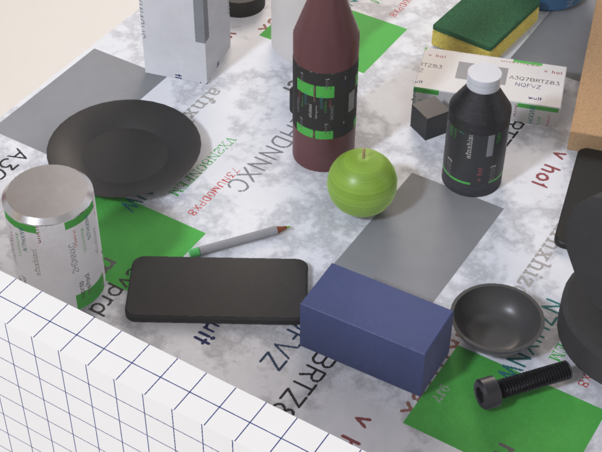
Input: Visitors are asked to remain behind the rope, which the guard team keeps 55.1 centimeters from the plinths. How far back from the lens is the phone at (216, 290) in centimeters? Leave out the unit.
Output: 110.2
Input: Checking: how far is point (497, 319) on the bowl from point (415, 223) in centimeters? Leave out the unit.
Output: 13.6
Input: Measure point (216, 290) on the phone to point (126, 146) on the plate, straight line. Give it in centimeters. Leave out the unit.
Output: 22
